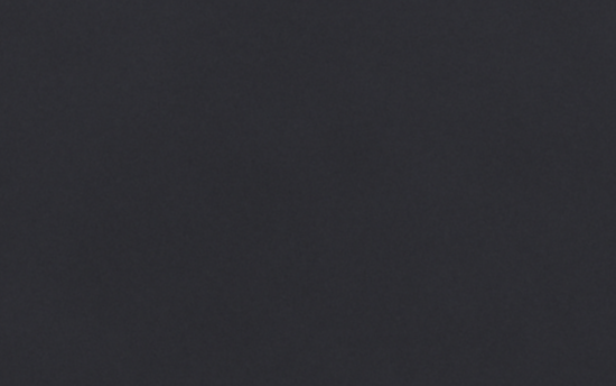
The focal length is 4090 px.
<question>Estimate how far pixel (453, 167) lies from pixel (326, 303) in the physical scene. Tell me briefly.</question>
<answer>I get 40 millimeters.</answer>
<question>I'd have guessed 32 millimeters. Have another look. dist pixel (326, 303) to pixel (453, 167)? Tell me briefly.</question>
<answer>It's about 40 millimeters.</answer>
